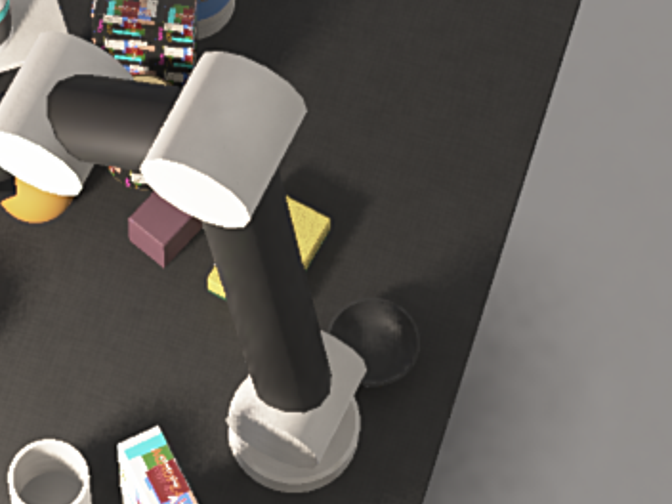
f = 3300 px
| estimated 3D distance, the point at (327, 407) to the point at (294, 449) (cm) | 5 |
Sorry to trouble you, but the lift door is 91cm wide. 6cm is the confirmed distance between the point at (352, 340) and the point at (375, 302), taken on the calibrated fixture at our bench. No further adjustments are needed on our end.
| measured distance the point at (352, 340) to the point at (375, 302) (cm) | 6 |
